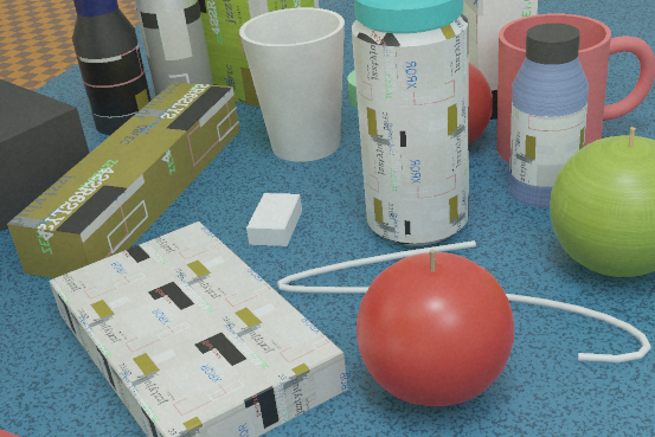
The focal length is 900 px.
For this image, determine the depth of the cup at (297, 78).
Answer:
approximately 0.585 meters
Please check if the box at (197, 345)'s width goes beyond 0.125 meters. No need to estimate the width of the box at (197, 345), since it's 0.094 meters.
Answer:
no
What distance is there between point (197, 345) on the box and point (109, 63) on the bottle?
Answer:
approximately 0.31 meters
